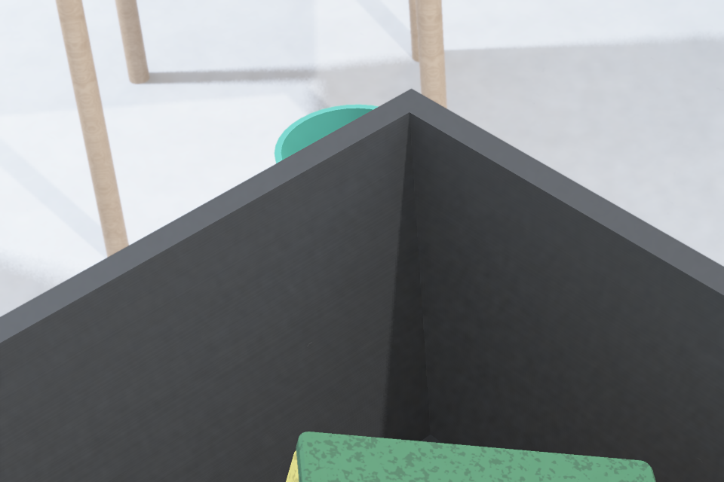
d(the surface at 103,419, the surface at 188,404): 0.038 m
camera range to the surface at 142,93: 2.425 m
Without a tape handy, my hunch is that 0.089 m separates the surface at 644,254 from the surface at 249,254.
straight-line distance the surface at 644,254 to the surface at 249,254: 0.141 m
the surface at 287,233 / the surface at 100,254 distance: 1.528 m
